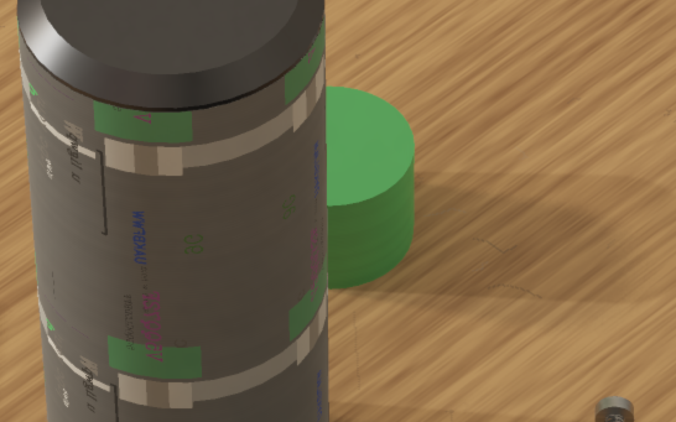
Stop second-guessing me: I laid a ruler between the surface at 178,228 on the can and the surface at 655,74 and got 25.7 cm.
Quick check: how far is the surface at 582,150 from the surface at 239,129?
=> 23.6 cm
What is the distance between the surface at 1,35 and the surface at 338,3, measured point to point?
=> I get 9.4 cm.
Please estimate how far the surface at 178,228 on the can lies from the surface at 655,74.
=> 25.7 cm, going by the figure you gave.
